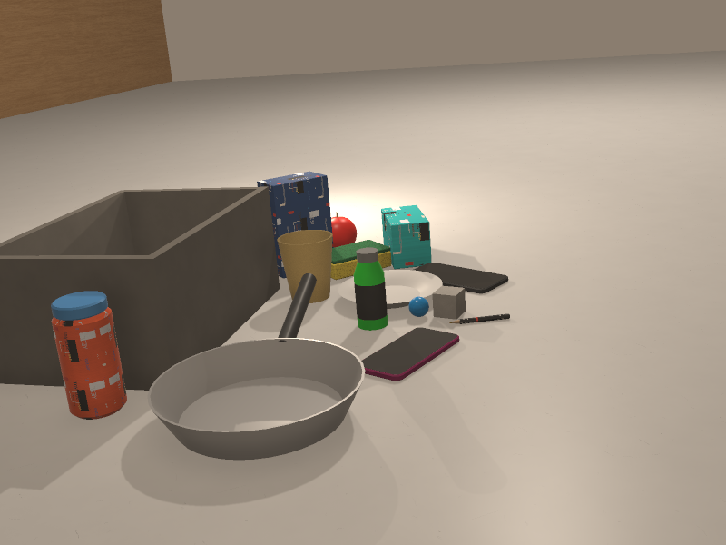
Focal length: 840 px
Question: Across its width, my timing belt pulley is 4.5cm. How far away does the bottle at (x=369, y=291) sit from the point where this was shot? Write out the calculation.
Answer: Actual span ≈ 4.1 cm
Edges: (355, 290), (385, 287)
Span in pixels = √((385 − 355)² + (290 − 287)²) = 30 px
Distance from the camera = focal length × actual span / span in pixels = 840 × 4.1 / 30 = 114.8 cm
